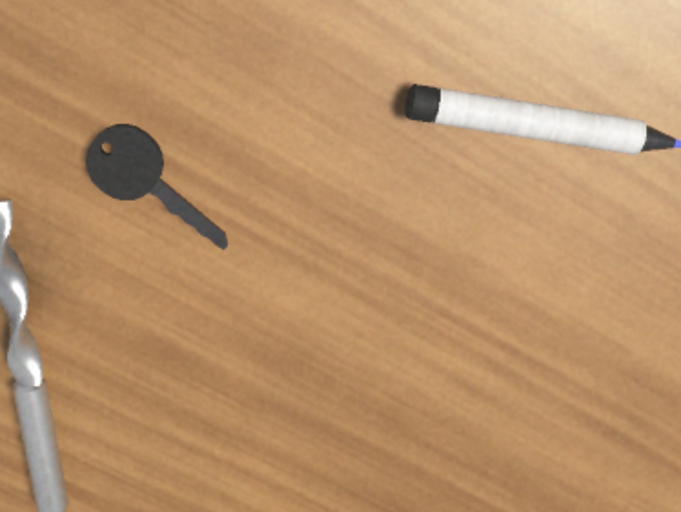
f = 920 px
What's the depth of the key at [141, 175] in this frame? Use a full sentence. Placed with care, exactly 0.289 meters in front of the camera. The key at [141, 175] has a depth from the camera of 0.289 meters.
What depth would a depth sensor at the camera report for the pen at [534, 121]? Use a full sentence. The camera sees the pen at [534, 121] at a depth of 0.283 meters.
